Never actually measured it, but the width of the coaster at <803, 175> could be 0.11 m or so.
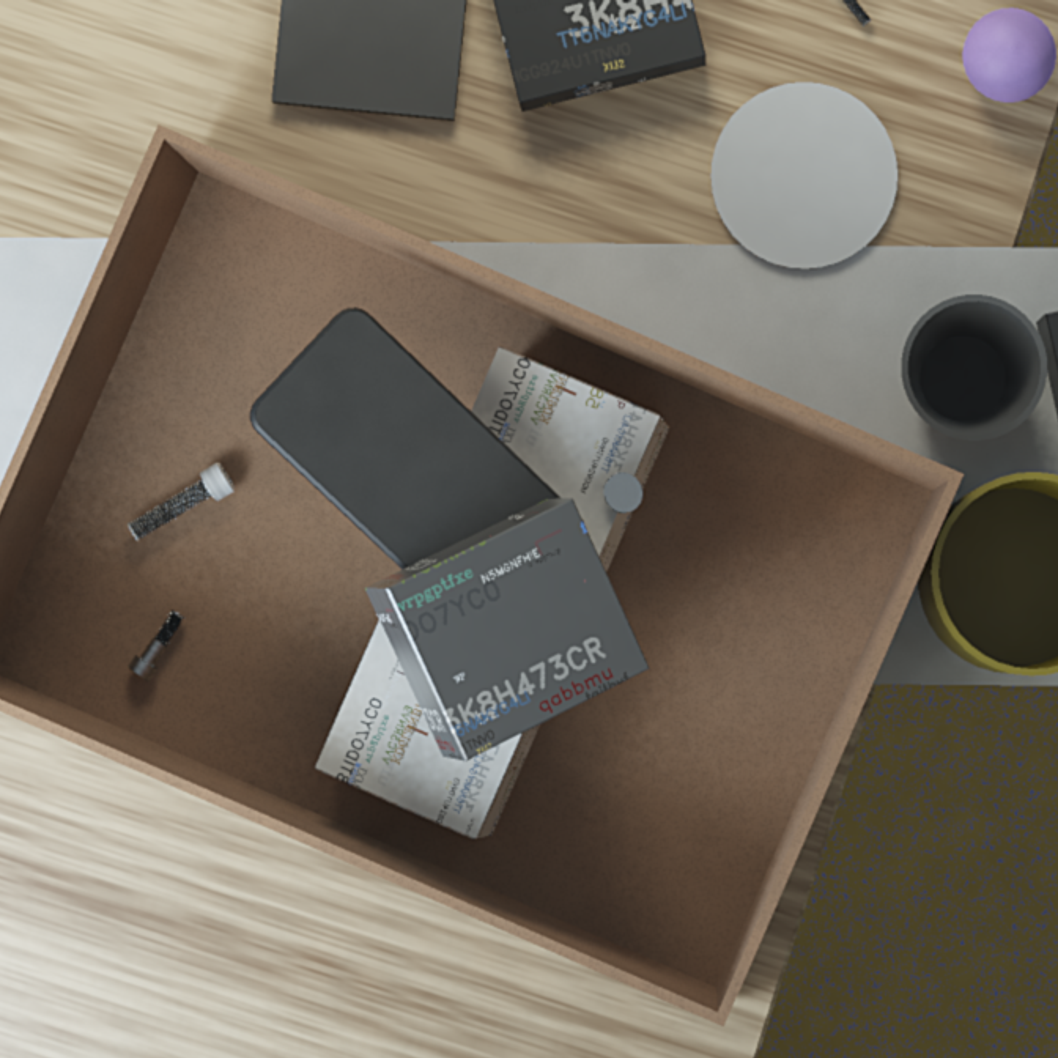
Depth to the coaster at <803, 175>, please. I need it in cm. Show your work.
True span ≈ 8.5 cm
Edges: (712, 175), (896, 175)
Apparent span = 896 − 712 = 184 px
Focal length ≈ 3830 px
Distance = focal length × true span ÷ apparent span = 3830 × 8.5 ÷ 184 = 176.9 cm
